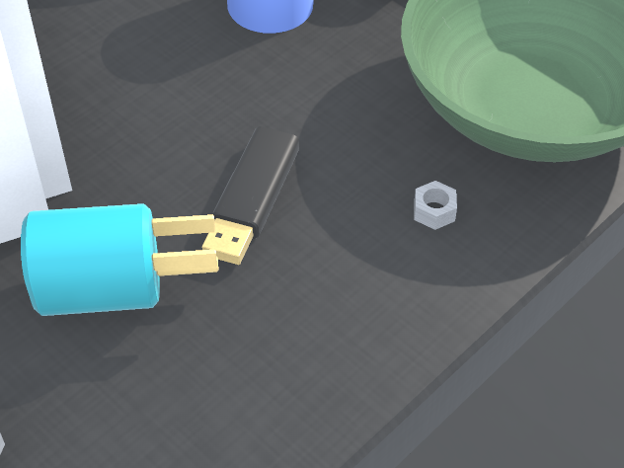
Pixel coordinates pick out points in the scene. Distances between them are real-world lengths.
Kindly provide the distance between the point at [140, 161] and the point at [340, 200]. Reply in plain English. It comes to 6.7 centimeters.
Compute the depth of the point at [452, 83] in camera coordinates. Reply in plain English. Around 40.8 centimeters.
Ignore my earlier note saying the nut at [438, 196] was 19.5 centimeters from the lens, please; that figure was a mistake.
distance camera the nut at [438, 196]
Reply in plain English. Around 38.1 centimeters.
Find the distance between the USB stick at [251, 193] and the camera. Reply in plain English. Approximately 37.5 centimeters.
